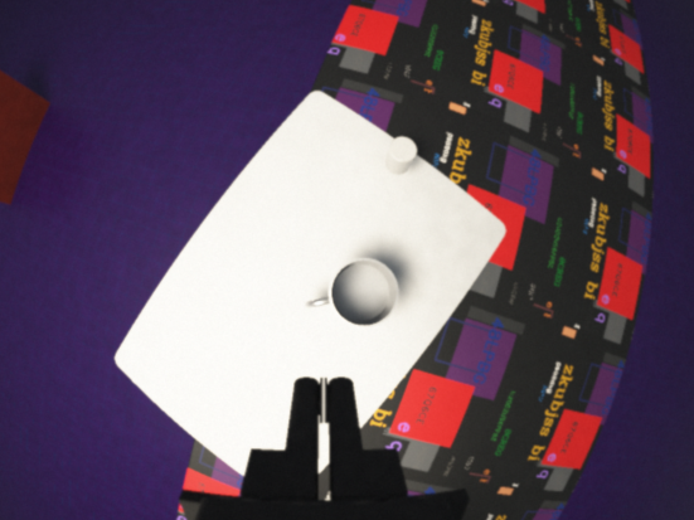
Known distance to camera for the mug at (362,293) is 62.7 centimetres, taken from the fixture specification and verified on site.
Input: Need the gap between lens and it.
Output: 62.7 centimetres
